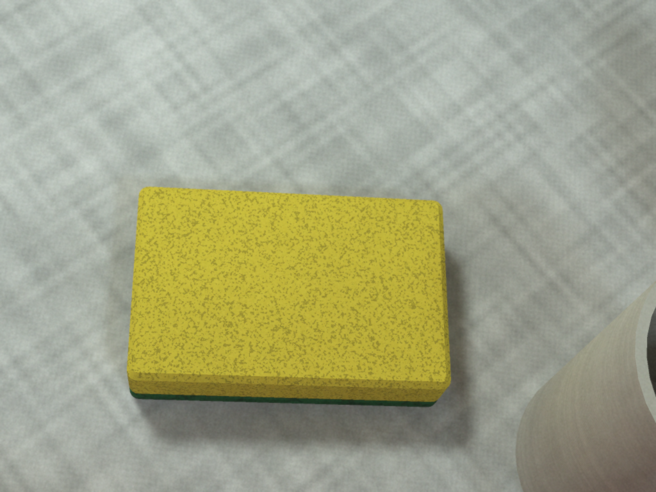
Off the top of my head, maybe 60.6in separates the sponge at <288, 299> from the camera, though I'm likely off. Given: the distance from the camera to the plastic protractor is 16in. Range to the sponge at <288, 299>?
14.4in
